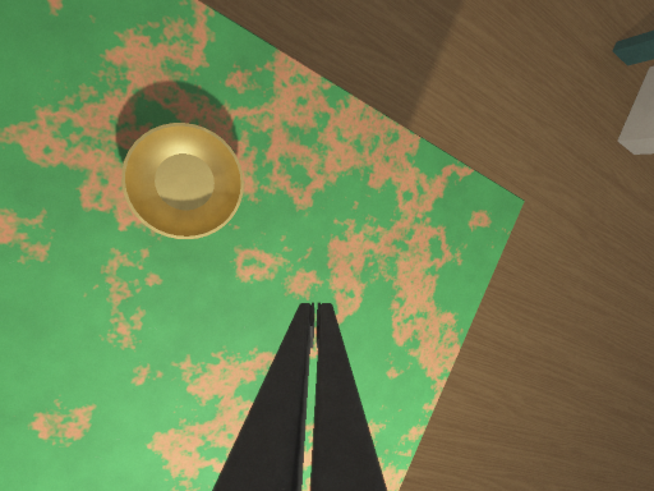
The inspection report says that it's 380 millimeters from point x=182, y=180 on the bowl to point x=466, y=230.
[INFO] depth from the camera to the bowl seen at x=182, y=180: 416 millimeters.
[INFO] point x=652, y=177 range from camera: 1829 millimeters.
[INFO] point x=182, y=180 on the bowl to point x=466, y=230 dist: 380 millimeters.
